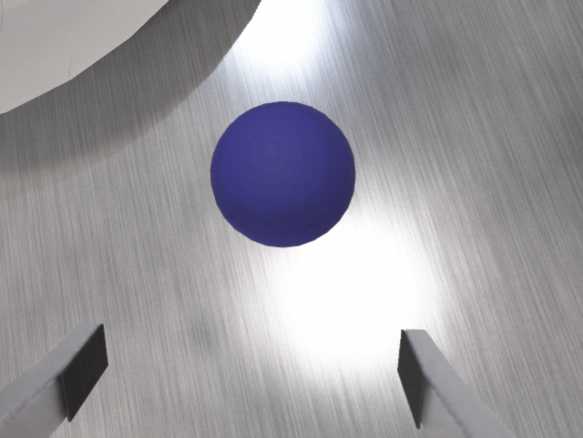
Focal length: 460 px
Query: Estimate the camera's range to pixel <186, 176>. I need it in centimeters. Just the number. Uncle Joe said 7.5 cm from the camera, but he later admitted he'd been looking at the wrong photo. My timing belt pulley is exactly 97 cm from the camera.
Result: 15.4
